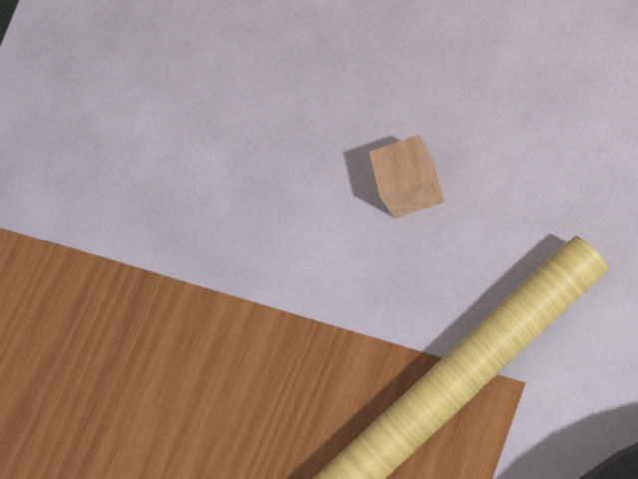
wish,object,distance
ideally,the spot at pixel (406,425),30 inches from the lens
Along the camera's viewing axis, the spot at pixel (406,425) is 23.8 inches out.
